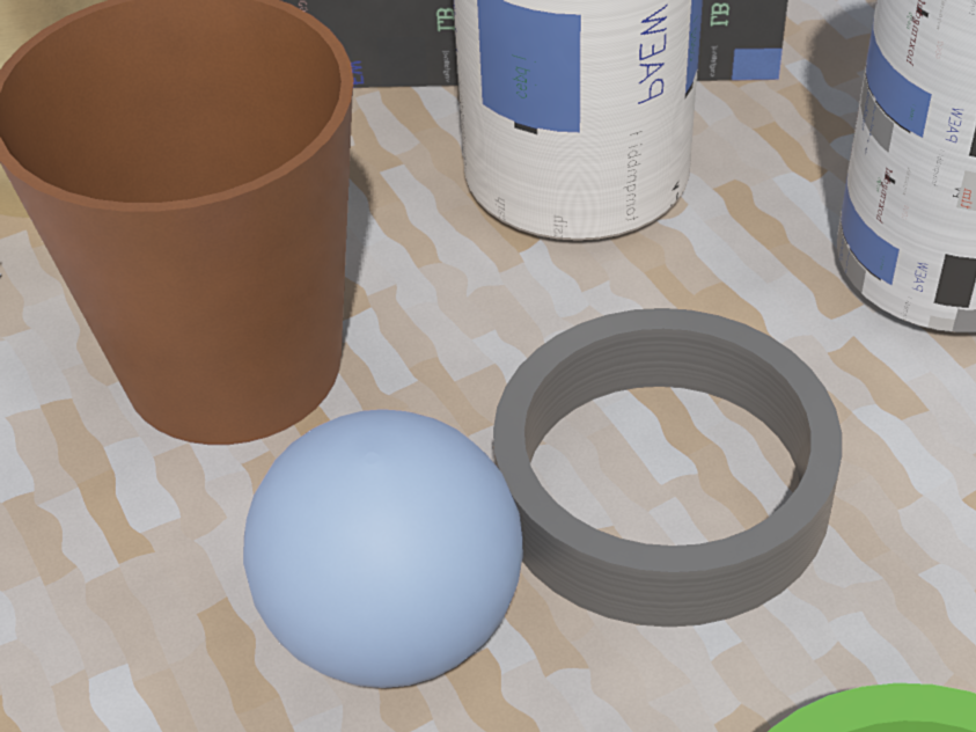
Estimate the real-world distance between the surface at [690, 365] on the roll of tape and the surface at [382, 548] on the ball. Around 13.7 centimeters
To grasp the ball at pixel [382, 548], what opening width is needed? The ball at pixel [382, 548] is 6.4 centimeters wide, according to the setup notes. 6.4 centimeters
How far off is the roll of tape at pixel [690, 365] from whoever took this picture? Around 46 centimeters
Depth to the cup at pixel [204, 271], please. Around 38.9 centimeters
